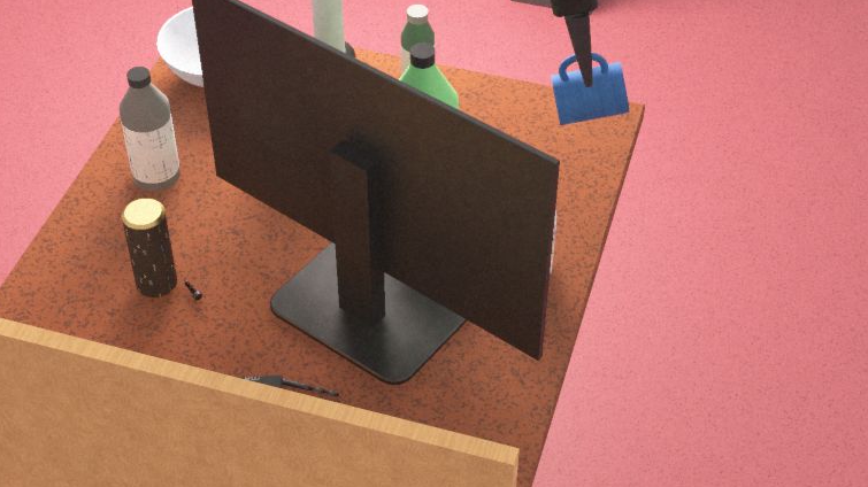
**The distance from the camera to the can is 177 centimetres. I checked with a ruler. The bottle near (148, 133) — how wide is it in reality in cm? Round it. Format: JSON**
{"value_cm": 6}

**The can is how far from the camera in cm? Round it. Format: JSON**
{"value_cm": 177}

